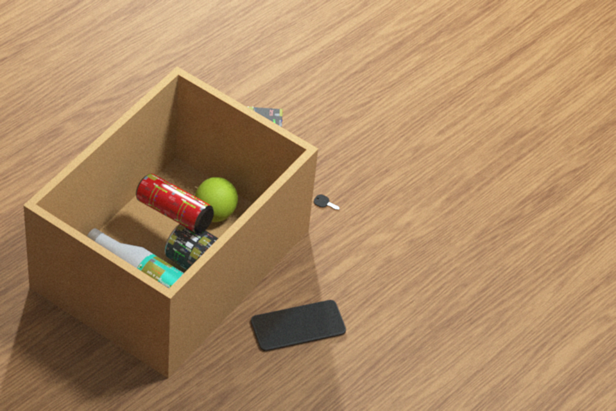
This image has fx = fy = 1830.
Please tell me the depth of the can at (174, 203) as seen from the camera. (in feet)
10.2 ft
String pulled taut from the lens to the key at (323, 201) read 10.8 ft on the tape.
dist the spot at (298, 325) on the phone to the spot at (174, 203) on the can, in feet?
1 ft
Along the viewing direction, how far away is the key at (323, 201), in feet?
10.8 ft
